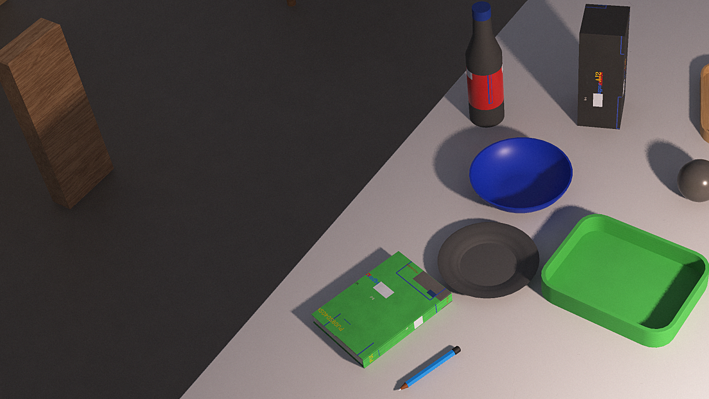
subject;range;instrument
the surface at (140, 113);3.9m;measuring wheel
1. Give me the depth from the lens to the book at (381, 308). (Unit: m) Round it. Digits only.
1.9
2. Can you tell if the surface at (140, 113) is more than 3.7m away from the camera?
Yes
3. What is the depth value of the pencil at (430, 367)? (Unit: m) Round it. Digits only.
1.9
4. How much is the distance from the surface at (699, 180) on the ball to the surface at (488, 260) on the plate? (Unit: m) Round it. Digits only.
0.4
